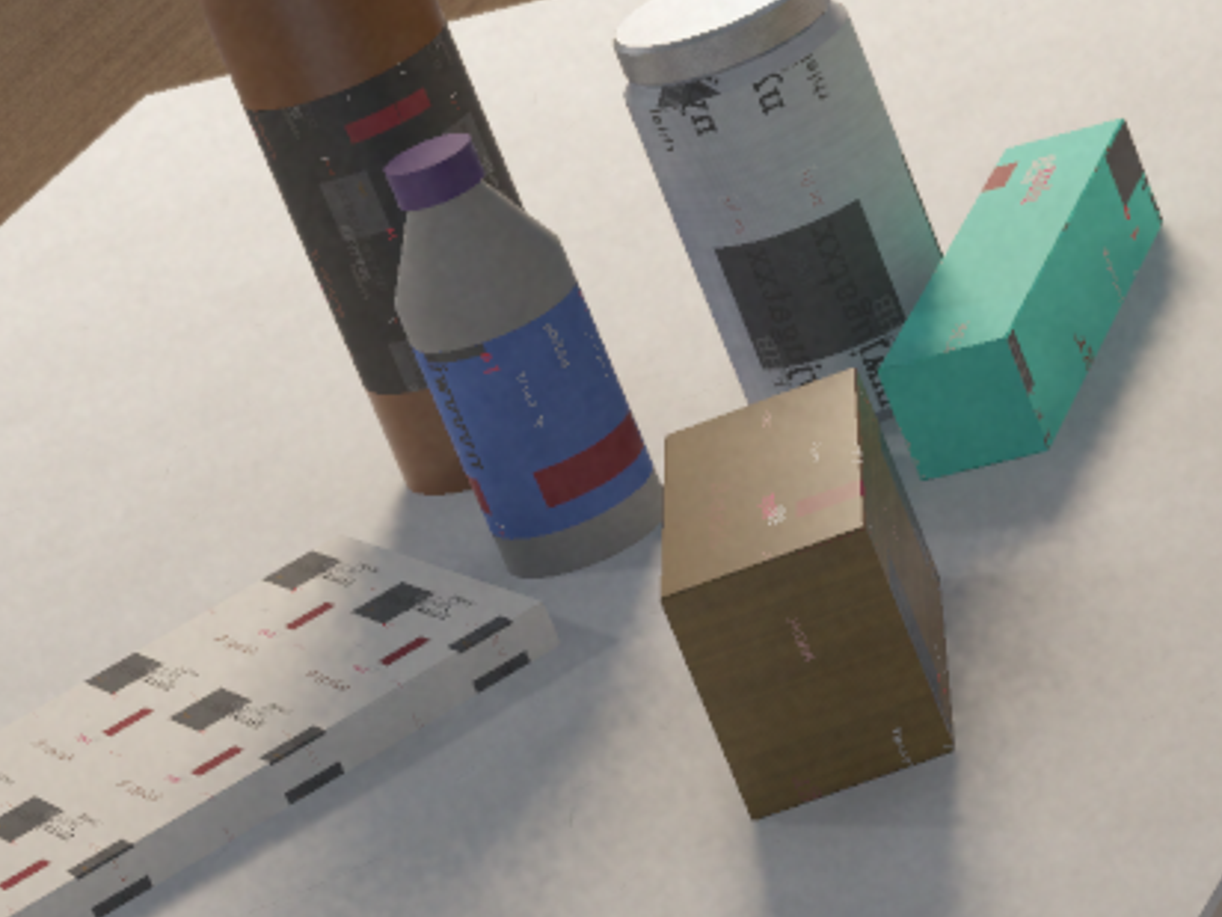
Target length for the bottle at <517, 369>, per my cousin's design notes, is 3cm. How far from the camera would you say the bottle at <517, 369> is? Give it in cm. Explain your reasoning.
True size ≈ 14.8 cm
Opposite edges: (421, 143), (600, 560)
Size in pixels = √((600 − 421)² + (560 − 143)²) = 454 px
Focal length ≈ 5710 px
Distance = focal length × true size ÷ size in pixels = 5710 × 14.8 ÷ 454 = 186.1 cm
